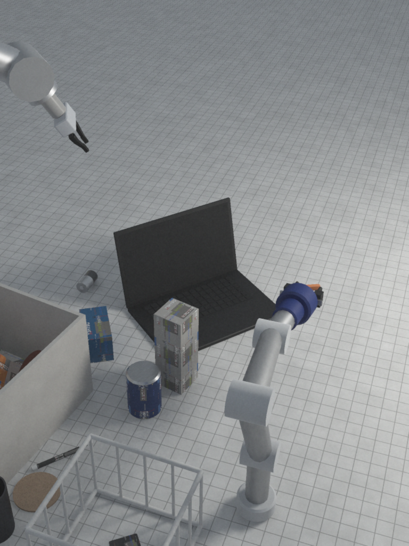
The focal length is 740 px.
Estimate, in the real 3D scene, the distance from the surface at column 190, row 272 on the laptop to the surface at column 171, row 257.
~0.08 metres
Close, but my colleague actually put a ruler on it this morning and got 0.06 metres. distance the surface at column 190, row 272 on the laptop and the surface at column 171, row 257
0.06 metres
